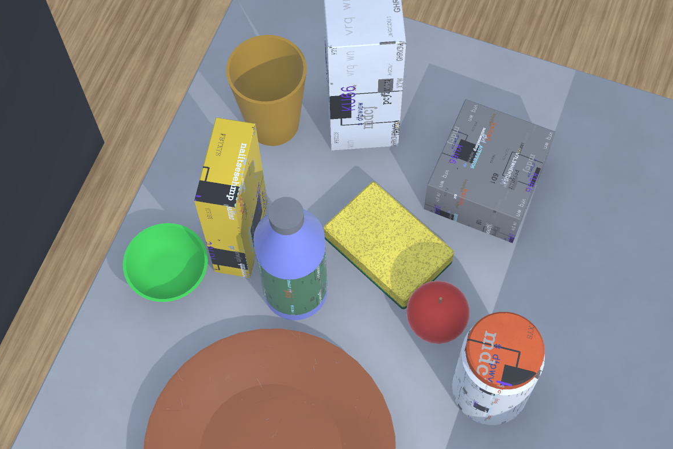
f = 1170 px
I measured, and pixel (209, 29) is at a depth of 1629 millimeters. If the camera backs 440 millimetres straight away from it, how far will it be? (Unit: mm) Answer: 2069 millimetres
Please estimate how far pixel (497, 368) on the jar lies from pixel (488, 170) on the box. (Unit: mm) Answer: 184 millimetres
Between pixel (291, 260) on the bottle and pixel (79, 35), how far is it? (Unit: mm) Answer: 925 millimetres
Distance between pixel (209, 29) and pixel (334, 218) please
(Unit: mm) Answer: 777 millimetres
